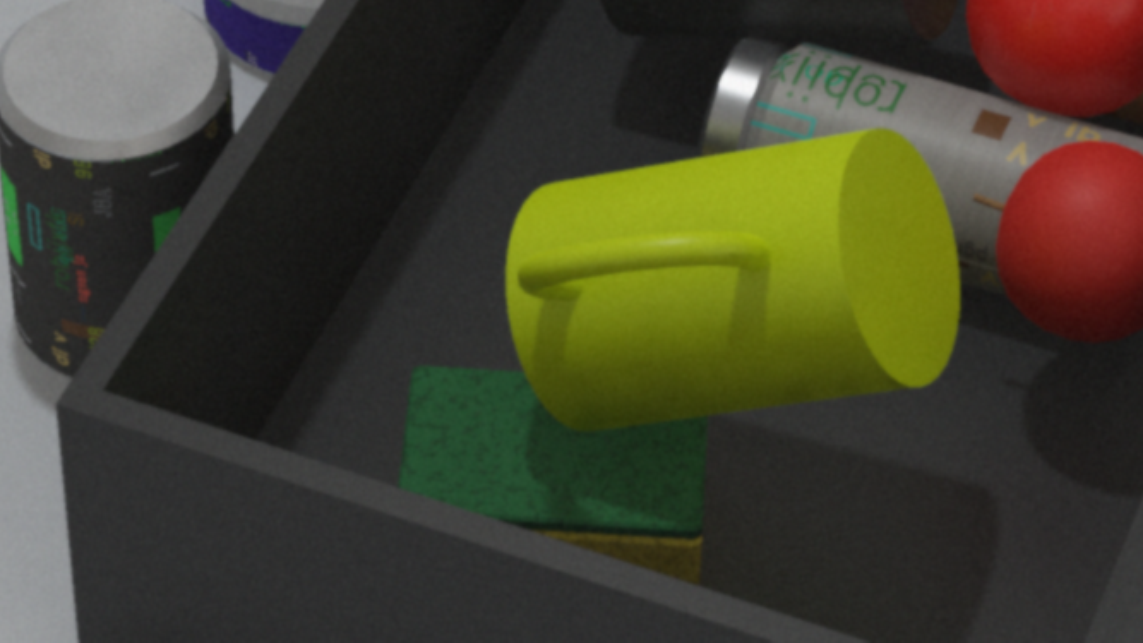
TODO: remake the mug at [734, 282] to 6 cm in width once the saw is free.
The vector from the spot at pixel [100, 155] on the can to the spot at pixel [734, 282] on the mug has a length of 20 cm.
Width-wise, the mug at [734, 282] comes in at 7 cm.
